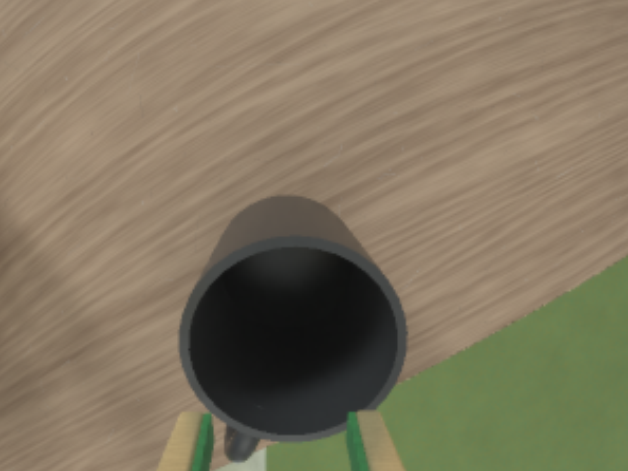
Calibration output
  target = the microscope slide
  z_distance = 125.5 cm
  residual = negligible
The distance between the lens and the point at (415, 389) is 103.1 cm.
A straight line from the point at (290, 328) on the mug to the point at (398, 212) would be 7.7 cm long.
